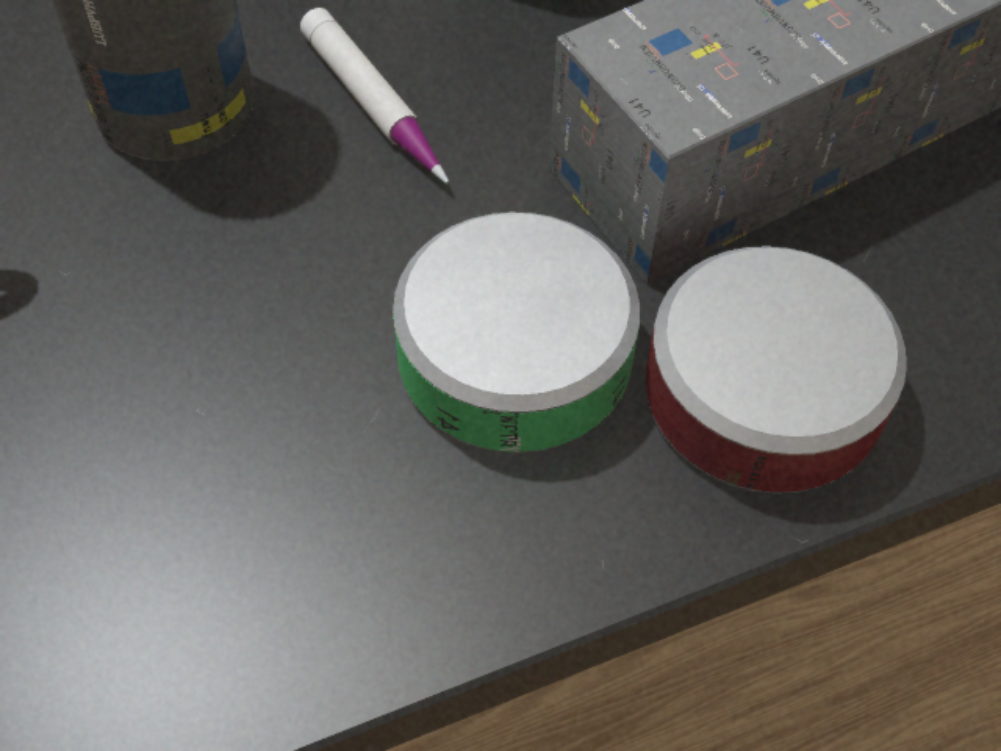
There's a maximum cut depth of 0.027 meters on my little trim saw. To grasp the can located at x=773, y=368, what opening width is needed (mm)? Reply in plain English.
Roughly 81 mm.
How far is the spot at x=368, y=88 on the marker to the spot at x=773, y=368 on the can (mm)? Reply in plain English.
Looks like 209 mm.
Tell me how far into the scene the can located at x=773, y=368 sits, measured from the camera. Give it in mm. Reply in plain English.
That's 414 mm.
